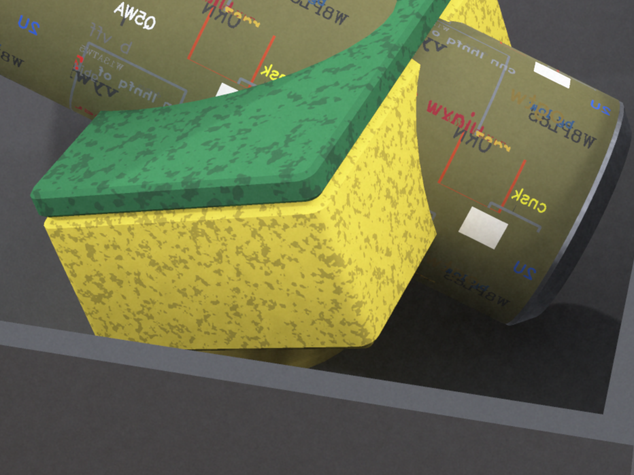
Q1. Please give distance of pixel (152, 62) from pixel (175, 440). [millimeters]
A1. approx. 87 mm

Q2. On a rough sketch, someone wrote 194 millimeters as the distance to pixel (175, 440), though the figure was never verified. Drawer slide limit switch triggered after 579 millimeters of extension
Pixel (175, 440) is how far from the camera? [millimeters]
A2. approx. 309 mm

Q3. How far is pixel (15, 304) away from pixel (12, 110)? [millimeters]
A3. approx. 76 mm

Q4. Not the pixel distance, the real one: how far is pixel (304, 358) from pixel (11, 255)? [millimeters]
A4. approx. 81 mm

